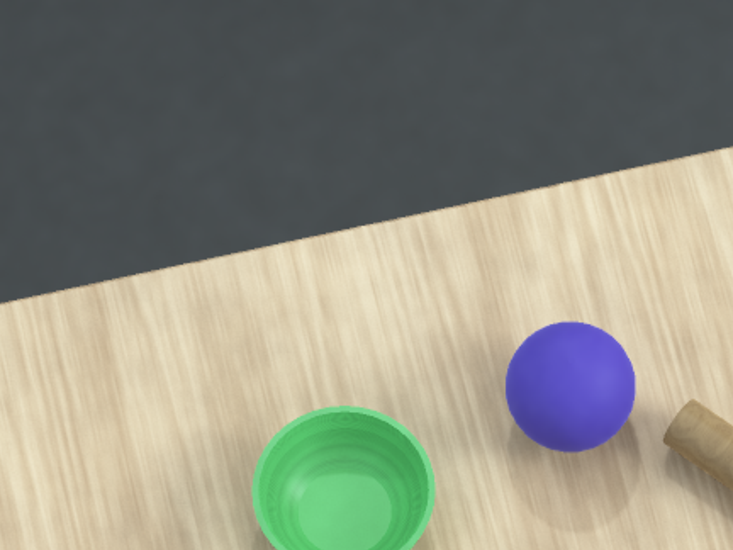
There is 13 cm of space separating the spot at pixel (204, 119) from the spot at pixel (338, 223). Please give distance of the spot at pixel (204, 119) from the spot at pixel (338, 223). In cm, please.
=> 13 cm.
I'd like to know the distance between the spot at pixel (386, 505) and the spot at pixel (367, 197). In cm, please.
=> About 117 cm.
